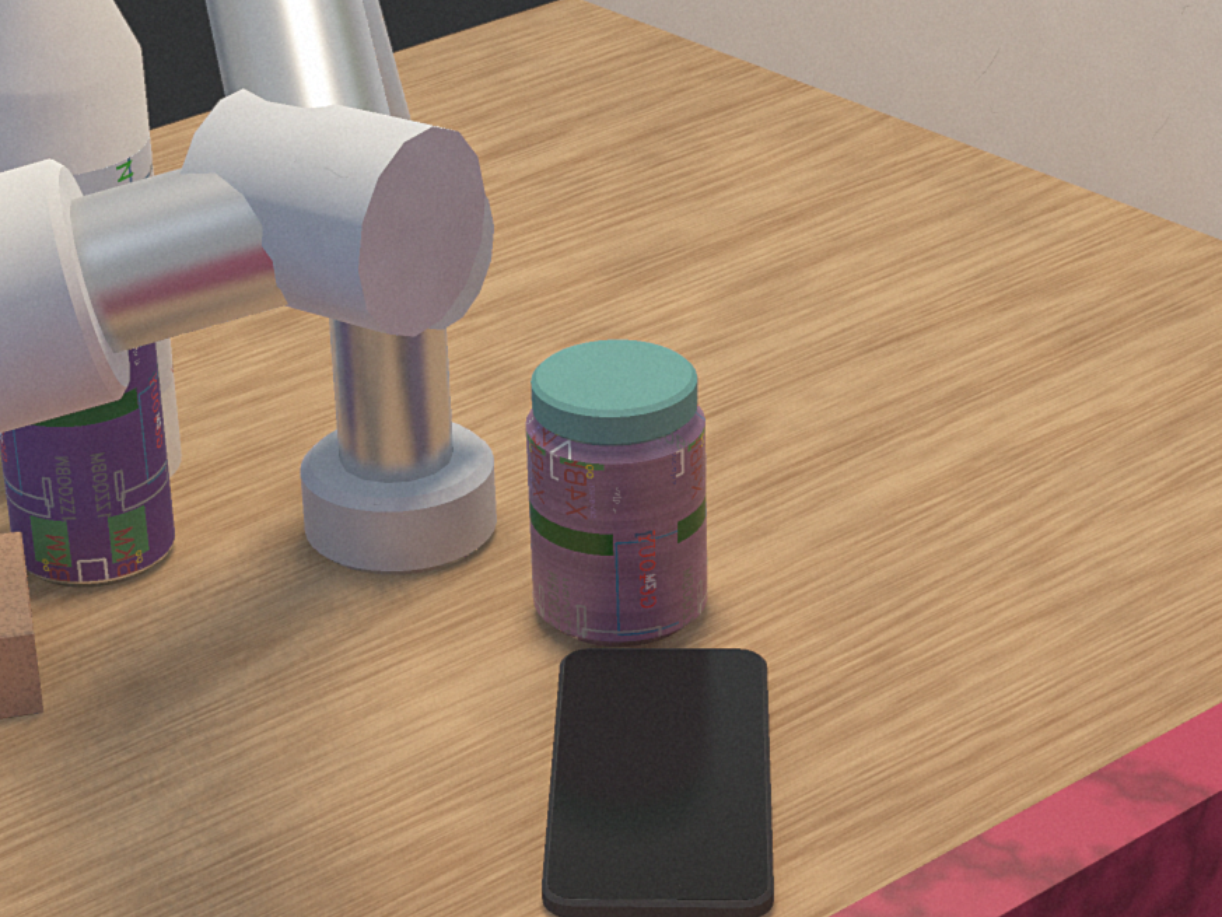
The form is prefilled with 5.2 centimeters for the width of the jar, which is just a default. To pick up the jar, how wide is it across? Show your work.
Depth: about 115.1 cm
Opposite edges: (529, 495), (706, 491)
Span in the image = sqrt((706 - 529)^2 + (495 - 491)^2) = 177 px
Focal length: about 3080 px
Physical span = depth * span in the image / focal length = 115.1 * 177 / 3080 = 6.6 cm
